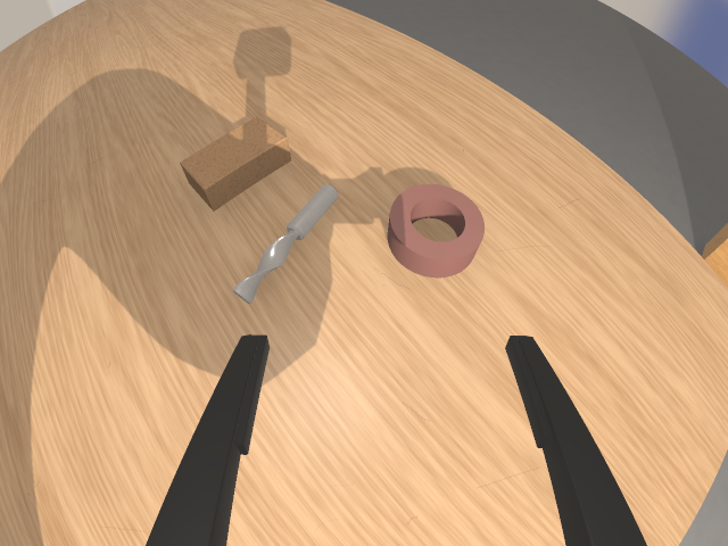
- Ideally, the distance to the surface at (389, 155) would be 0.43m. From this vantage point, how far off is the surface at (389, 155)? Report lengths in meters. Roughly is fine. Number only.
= 0.26
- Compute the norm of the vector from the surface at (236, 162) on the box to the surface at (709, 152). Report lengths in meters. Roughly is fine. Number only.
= 2.39
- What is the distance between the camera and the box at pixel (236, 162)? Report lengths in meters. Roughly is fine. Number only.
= 0.22
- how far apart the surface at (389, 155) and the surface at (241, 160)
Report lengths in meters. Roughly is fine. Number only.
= 0.11
